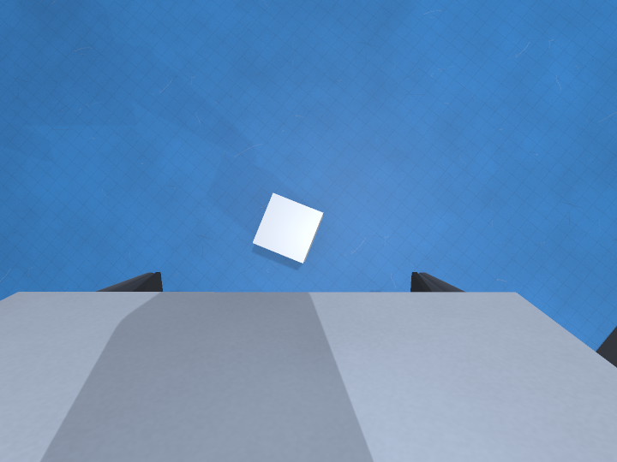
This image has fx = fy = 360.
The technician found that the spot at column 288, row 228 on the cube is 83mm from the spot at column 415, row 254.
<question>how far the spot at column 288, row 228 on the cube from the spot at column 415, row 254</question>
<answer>83mm.</answer>
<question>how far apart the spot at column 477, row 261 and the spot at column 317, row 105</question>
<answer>139mm.</answer>
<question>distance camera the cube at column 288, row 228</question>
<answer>195mm.</answer>
